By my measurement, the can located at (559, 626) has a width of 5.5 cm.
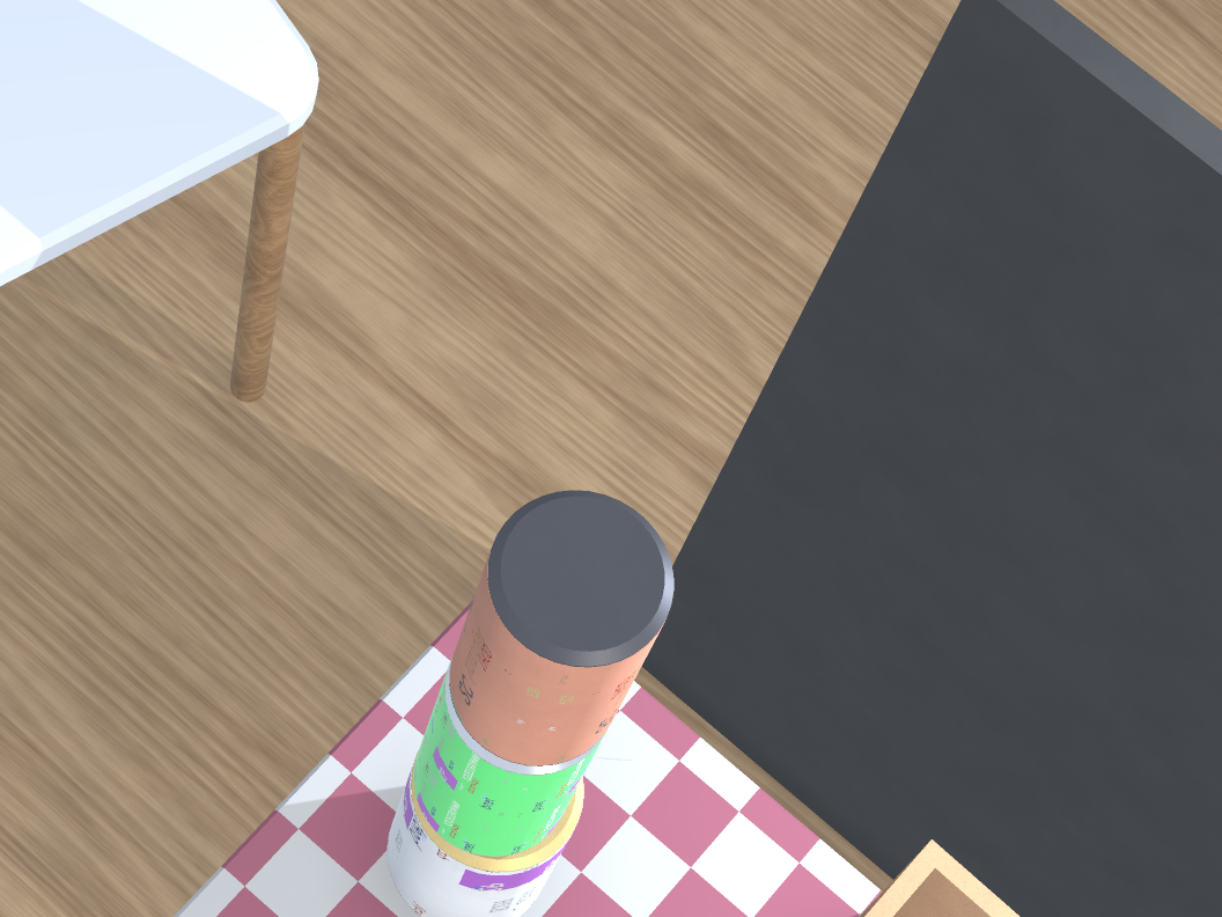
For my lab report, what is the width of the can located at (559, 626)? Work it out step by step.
Physical size ≈ 5.5 cm (your figure)
Answer: 5.5 cm
